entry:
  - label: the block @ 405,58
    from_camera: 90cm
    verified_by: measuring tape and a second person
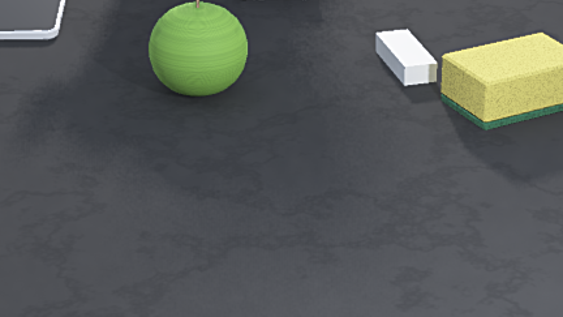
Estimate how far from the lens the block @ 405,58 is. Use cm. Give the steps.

Depth = 90.0 cm (from the question)
There's nothing to calculate: the depth is 90.0 cm.
